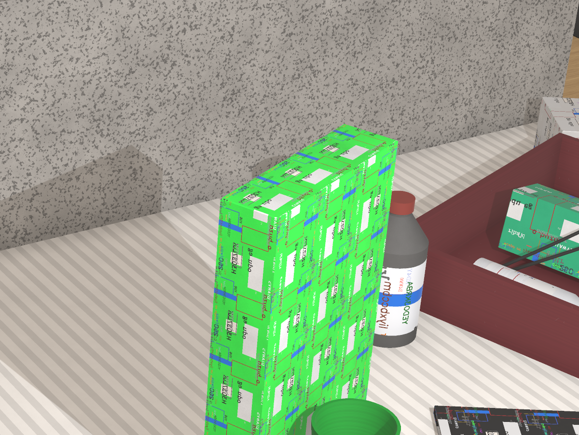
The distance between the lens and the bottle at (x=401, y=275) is 1.6 metres.
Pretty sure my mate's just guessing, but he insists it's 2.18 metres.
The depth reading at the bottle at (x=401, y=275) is 1.6 metres.
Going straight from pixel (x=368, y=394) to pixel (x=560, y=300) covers 0.22 metres.
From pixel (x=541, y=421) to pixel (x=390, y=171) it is 0.33 metres.
